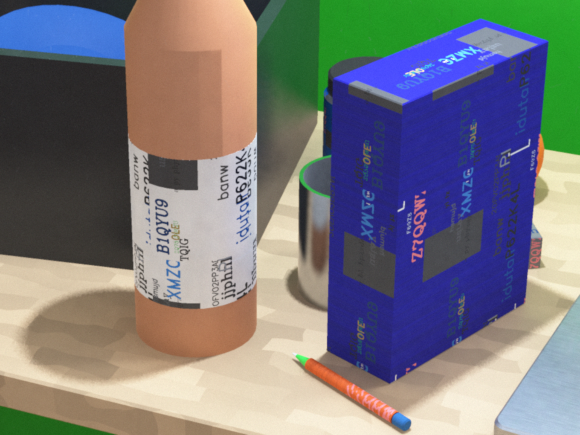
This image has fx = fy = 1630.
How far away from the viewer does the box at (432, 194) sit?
Roughly 108 centimetres from the viewpoint.
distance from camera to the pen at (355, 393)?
I'd say 110 centimetres.
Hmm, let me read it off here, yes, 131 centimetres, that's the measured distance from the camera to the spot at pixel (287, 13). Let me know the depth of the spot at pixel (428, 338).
That's 114 centimetres.
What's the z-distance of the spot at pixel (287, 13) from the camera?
131 centimetres from the camera.
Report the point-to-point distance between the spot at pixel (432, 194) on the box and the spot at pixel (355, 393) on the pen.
Straight line: 14 centimetres.
